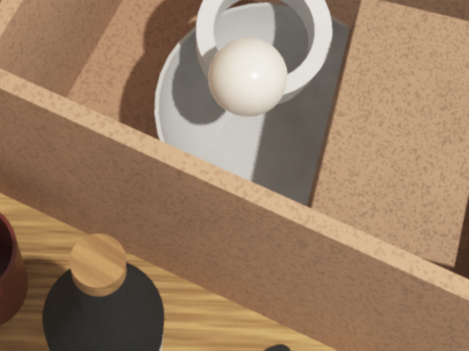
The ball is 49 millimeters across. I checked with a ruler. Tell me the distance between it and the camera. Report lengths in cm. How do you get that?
Physical size = 4.9 cm (your figure)
Endpoints: (212, 59), (282, 94)
Apparent size = √((282 − 212)² + (94 − 59)²) = 78 px
Focal length ≈ 1150 px
Depth = focal length × physical size / apparent size = 1150 × 4.9 / 78 = 72.2 cm
